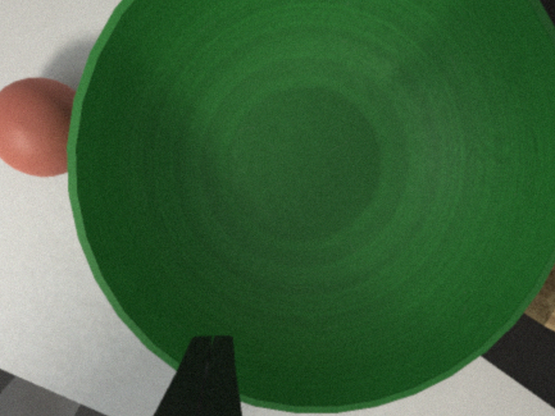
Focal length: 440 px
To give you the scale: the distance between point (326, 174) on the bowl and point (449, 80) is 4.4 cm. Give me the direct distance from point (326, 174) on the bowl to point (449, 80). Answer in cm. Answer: 4.4 cm
